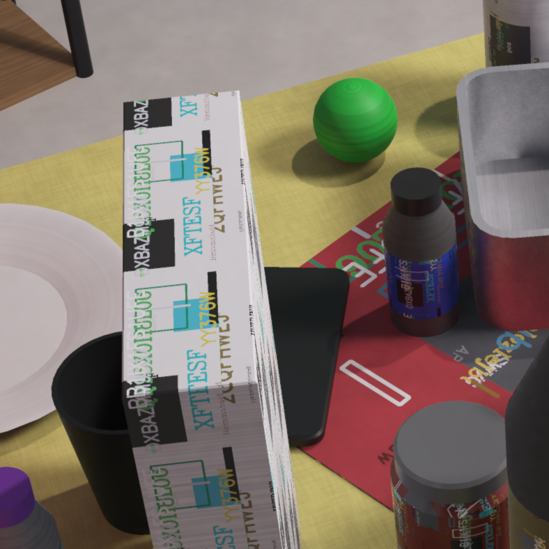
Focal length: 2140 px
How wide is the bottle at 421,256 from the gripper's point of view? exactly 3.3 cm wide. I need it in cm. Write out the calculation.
Real size ≈ 3.3 cm (given)
So the width is 3.3 cm.
